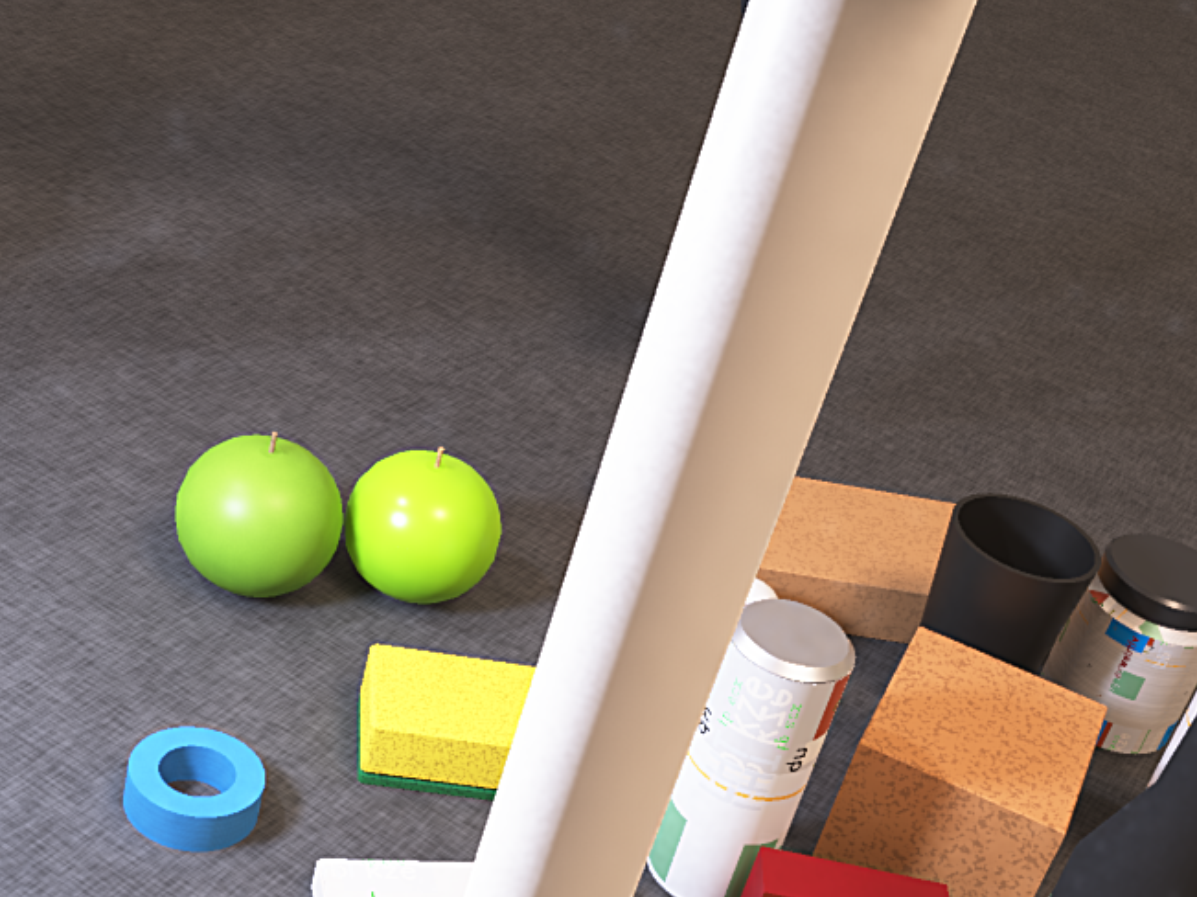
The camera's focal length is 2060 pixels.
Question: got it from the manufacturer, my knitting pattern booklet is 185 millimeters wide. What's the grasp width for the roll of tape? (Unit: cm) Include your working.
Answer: Distance: about 83.5 cm
Edges: (128, 776), (259, 802)
Span in the image = sqrt((259 - 128)^2 + (802 - 776)^2) = 134 px
Physical span = distance * span in the image / focal length = 83.5 * 134 / 2060 = 5.4 cm
